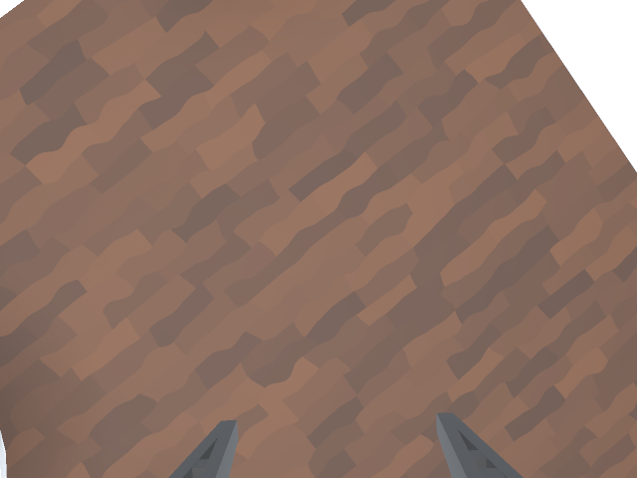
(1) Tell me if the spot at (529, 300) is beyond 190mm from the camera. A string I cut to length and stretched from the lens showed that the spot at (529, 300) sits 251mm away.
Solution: yes
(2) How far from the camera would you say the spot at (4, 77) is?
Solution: 211mm
